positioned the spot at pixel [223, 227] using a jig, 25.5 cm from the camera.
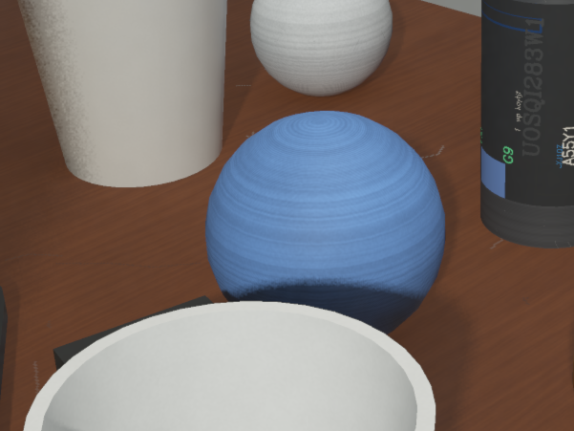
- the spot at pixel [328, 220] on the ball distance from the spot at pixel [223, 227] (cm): 2.3
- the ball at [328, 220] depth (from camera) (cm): 24.4
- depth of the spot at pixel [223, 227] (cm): 25.5
